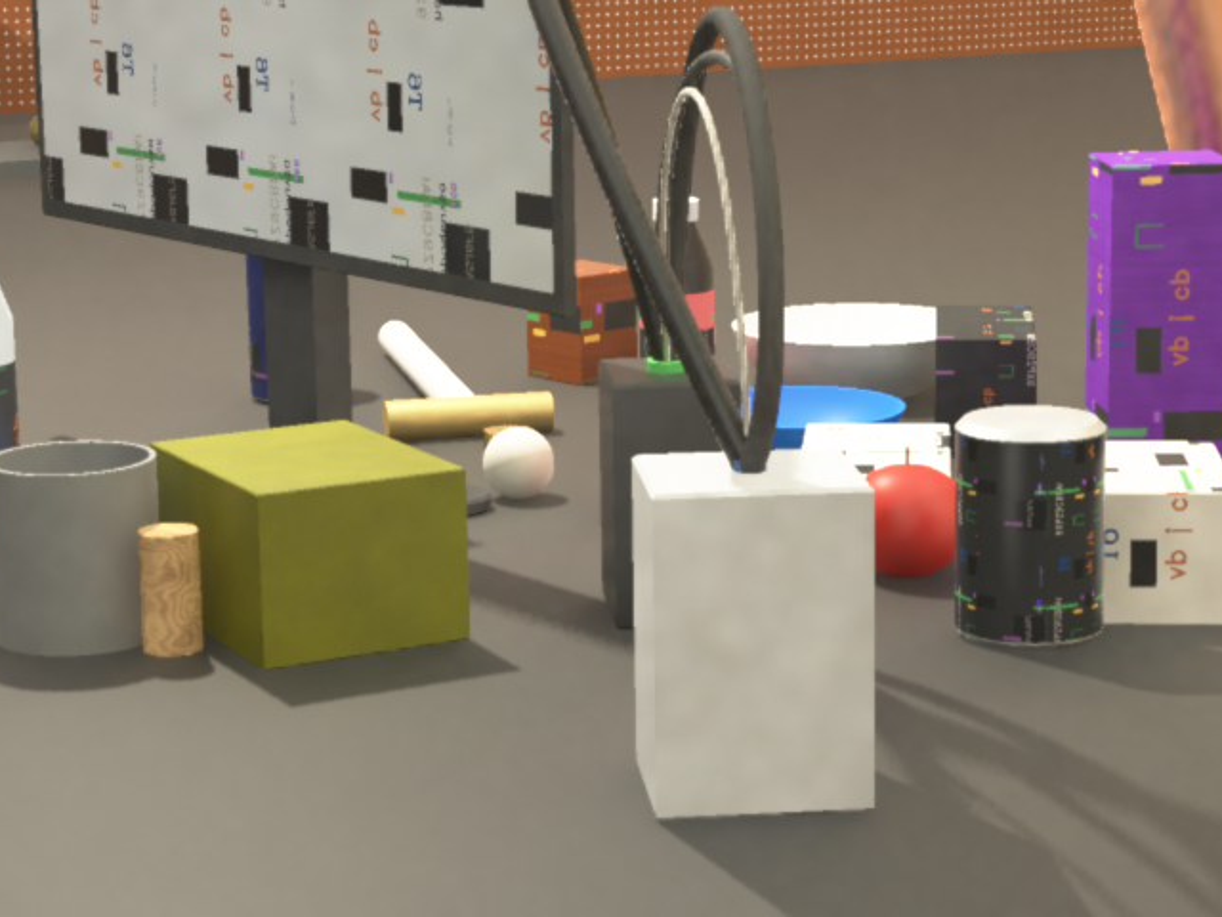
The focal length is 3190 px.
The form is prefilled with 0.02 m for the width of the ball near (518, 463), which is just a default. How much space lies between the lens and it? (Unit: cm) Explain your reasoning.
Physical size ≈ 4.1 cm
Edges: (484, 463), (552, 463)
Size in the image = 552 - 484 = 68 px
Distance = focal length * physical size / size in the image = 3190 * 4.1 / 68 = 192.3 cm
